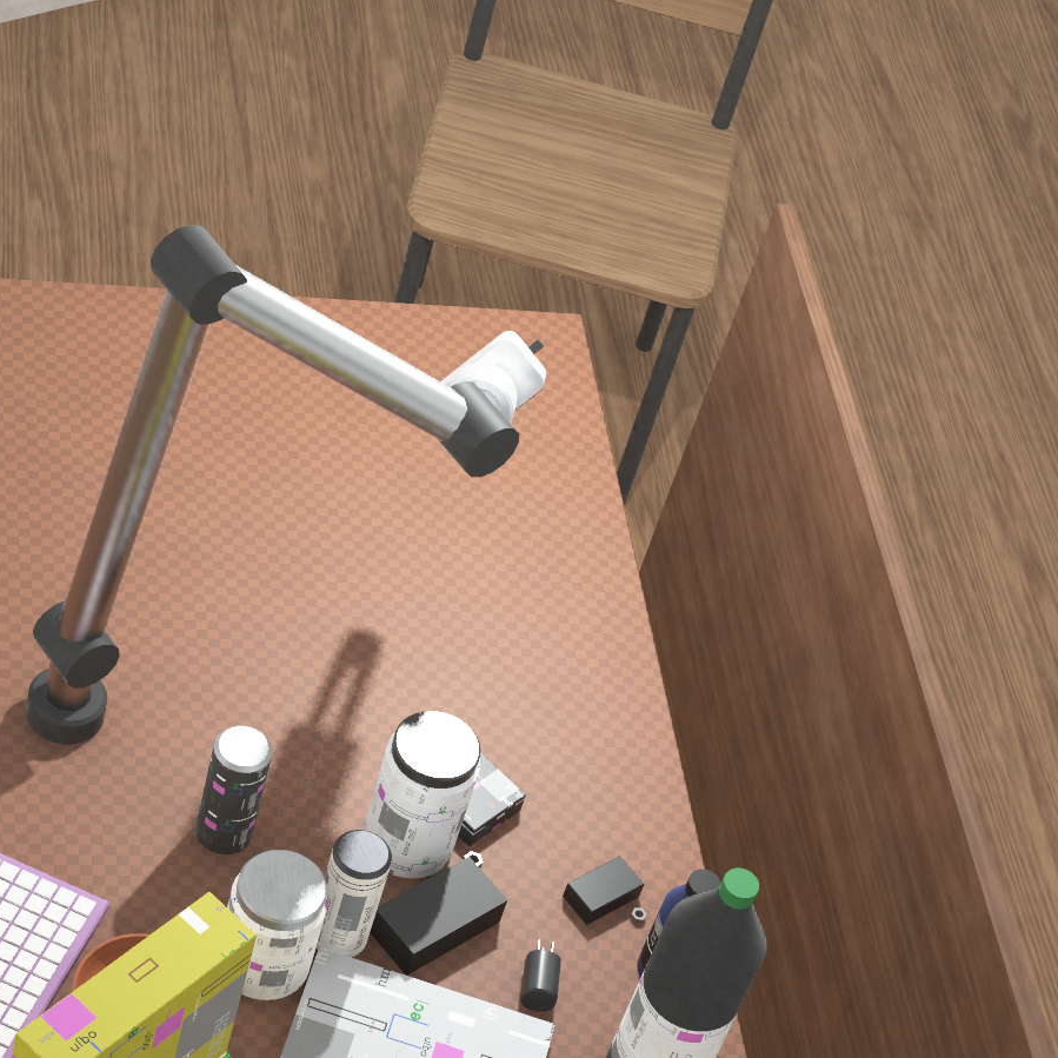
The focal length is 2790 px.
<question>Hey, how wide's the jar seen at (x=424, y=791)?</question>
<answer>I'd say 0.3 ft.</answer>
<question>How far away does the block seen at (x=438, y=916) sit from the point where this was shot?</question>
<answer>About 8.3 ft.</answer>
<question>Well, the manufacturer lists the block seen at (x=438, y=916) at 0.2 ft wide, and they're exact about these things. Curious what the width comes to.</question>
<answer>No need to estimate: it's 0.2 ft.</answer>
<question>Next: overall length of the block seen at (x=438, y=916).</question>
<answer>0.4 ft.</answer>
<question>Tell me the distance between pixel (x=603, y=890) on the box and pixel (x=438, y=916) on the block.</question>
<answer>I get 0.5 ft.</answer>
